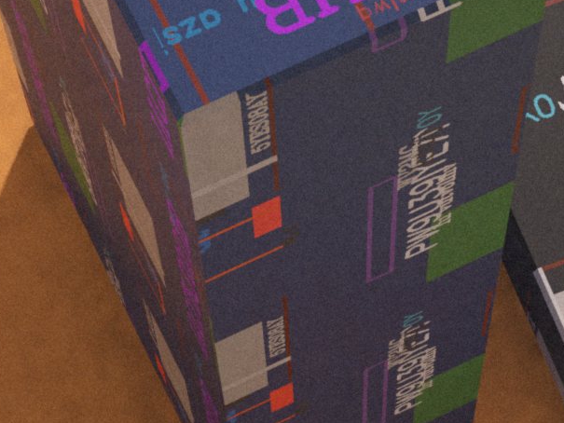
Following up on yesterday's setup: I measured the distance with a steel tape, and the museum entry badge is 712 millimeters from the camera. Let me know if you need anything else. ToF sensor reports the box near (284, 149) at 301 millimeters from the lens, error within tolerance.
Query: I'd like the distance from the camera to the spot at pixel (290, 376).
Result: 386 millimeters.
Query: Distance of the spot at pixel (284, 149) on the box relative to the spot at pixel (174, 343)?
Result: 126 millimeters.
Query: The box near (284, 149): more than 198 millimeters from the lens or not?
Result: Yes.
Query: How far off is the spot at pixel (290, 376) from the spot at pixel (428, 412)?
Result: 65 millimeters.
